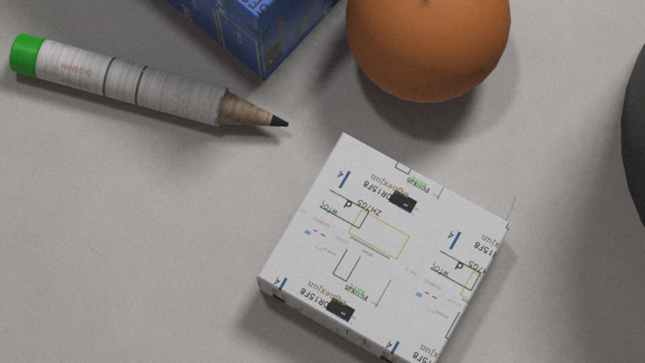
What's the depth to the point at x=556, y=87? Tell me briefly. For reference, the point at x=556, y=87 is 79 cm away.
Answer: The point at x=556, y=87 has a depth from the camera of 79 cm.
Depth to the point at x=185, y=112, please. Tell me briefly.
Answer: The distance from the camera to the point at x=185, y=112 is 76.9 cm.
